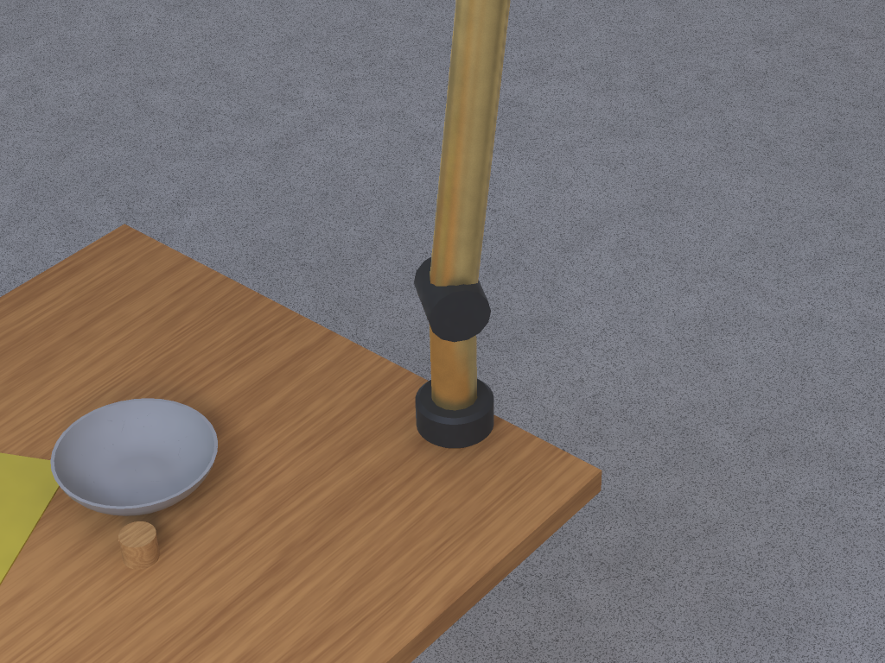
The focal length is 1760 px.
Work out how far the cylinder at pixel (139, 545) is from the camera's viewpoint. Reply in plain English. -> The z-distance from the camera to the cylinder at pixel (139, 545) is 1.41m.
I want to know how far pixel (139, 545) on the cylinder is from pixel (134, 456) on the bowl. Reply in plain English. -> Measured in 3D, the distance from pixel (139, 545) on the cylinder to pixel (134, 456) on the bowl is 0.14m.
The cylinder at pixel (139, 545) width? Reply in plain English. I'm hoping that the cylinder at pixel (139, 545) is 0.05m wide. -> In reality, the cylinder at pixel (139, 545) is 0.03m wide.
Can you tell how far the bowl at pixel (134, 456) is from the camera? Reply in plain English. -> The depth of the bowl at pixel (134, 456) is 1.53m.
